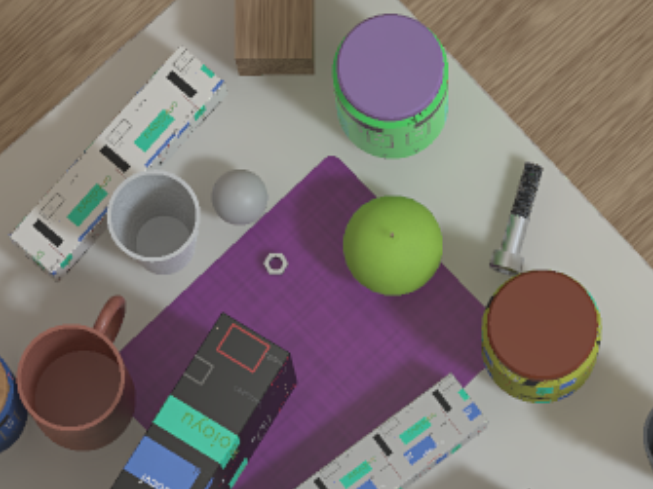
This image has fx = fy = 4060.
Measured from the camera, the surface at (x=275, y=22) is 10.1 ft away.
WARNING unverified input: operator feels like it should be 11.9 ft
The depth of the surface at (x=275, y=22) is 10.1 ft.
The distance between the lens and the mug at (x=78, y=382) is 10.1 ft.
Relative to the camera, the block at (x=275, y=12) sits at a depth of 10.1 ft.
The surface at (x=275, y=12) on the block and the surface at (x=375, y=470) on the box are 1.2 ft apart.
